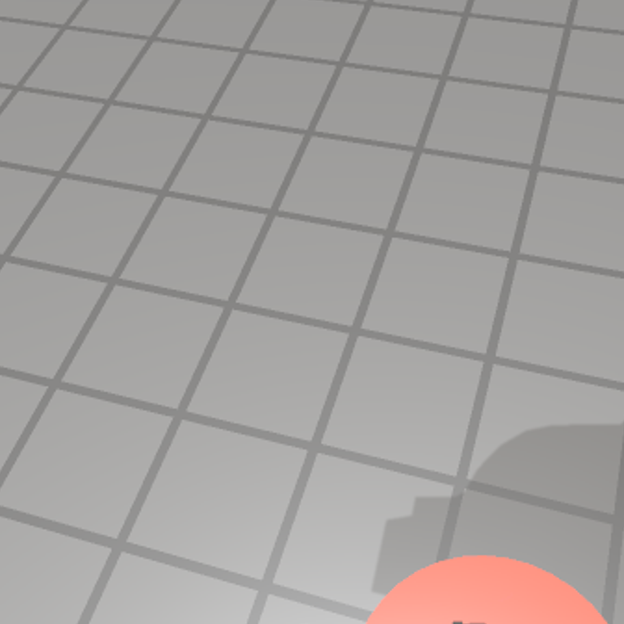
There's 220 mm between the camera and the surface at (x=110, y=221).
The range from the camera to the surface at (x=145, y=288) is 206 mm.
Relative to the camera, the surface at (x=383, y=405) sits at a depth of 181 mm.
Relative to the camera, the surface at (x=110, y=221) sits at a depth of 220 mm.
